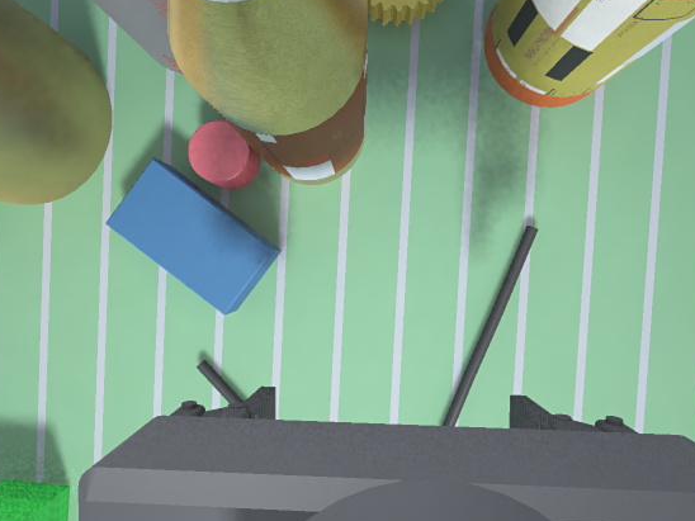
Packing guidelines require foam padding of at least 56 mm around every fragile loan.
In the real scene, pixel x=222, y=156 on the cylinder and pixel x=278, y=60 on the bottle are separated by 110 mm, point to point.
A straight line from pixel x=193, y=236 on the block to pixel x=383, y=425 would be 150 mm long.
